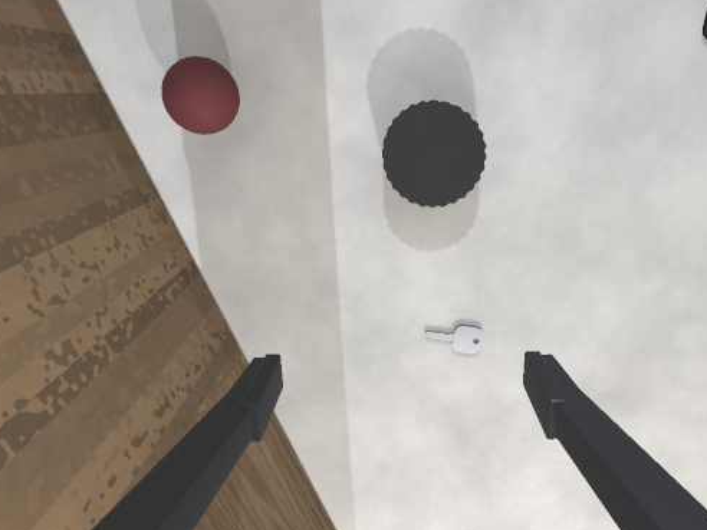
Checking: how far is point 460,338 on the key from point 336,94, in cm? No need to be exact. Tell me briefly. 17 centimetres
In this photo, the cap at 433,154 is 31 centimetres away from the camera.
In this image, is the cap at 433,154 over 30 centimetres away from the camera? Yep.
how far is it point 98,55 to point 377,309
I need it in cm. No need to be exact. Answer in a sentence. I get 23 centimetres.
